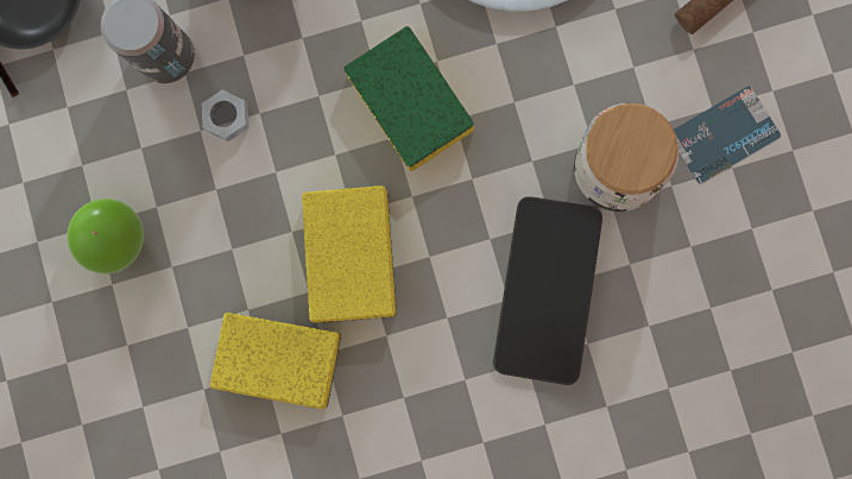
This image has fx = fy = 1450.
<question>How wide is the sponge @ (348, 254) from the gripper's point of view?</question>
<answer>Around 2.9 inches.</answer>
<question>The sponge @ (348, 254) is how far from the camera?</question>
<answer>Around 49.7 inches.</answer>
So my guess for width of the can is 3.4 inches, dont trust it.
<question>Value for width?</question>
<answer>Around 2 inches.</answer>
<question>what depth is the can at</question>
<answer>Around 47.1 inches.</answer>
